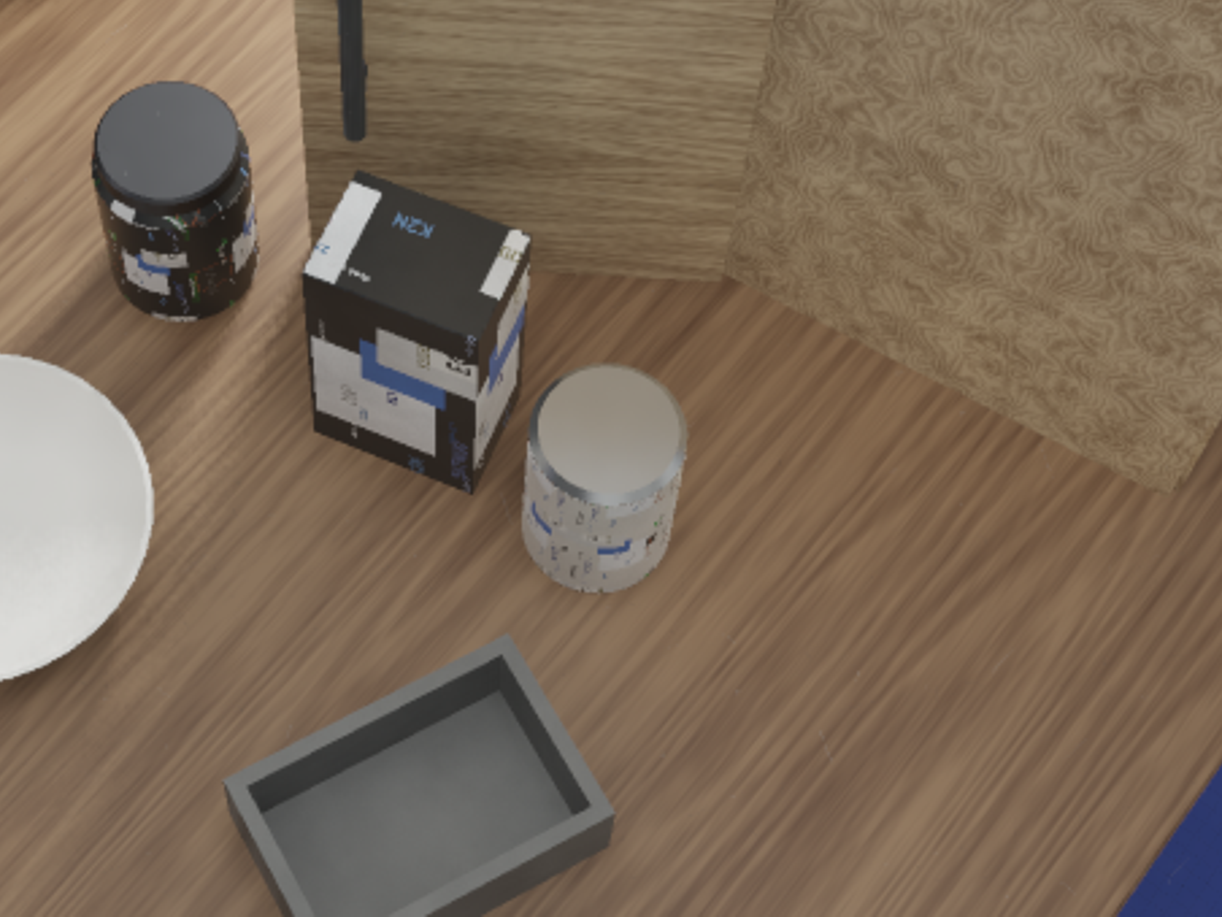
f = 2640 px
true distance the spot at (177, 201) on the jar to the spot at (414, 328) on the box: 0.15 meters.
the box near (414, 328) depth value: 1.2 meters.
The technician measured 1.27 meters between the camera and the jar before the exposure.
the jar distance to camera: 1.27 meters.
